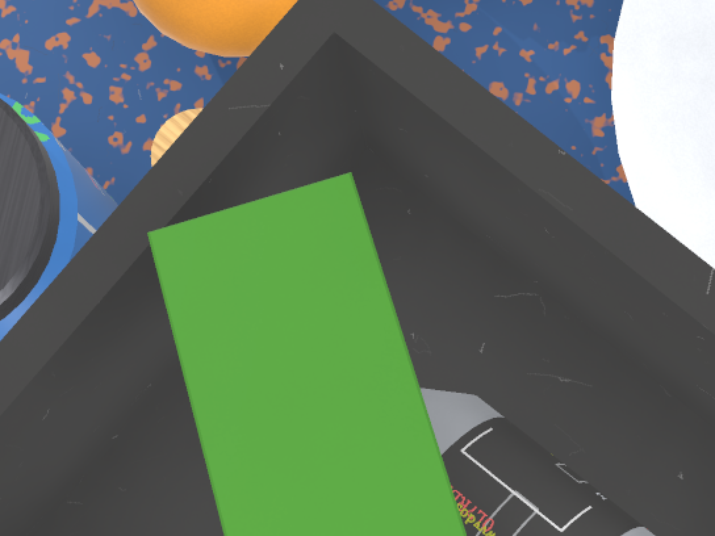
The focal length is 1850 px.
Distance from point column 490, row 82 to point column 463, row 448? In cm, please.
around 14.9cm
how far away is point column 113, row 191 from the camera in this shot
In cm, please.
around 57.8cm
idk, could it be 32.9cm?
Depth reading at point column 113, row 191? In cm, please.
around 57.8cm
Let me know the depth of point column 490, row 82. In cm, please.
around 57.5cm
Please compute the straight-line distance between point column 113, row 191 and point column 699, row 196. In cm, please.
around 18cm
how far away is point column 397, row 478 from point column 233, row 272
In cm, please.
around 6.3cm
